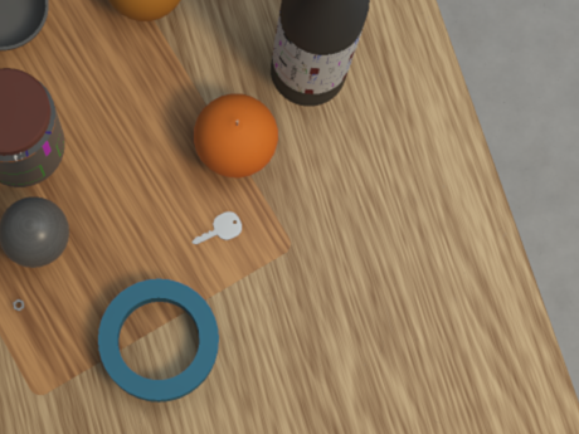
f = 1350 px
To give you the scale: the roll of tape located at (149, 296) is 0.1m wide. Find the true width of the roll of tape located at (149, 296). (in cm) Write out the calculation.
True size = 10.0 cm (given)
There's nothing to calculate: the width is 10.0 cm.
